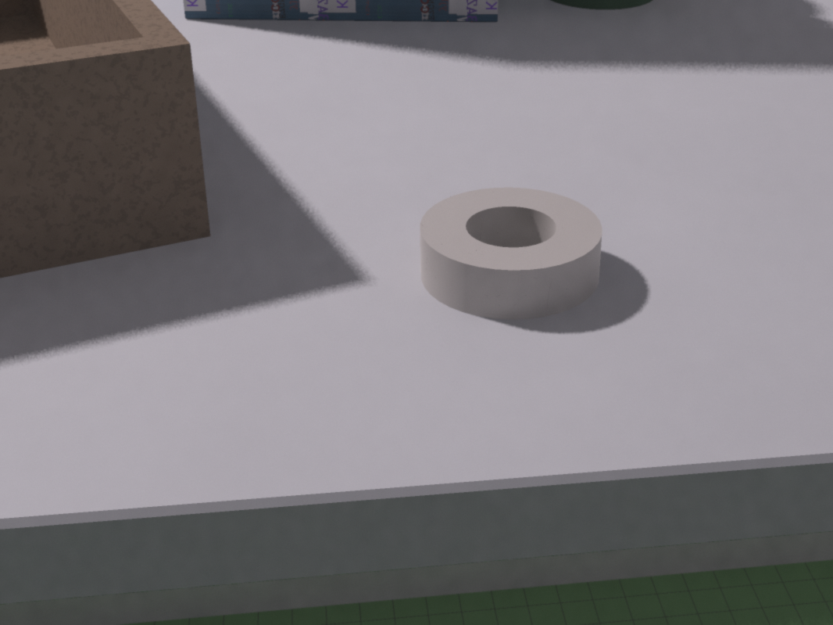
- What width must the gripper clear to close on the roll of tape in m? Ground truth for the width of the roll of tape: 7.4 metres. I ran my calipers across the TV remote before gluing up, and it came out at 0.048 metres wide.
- That 7.4 metres doesn't fit this picture. I'd estimate 0.062 metres.
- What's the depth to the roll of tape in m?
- About 0.434 metres.
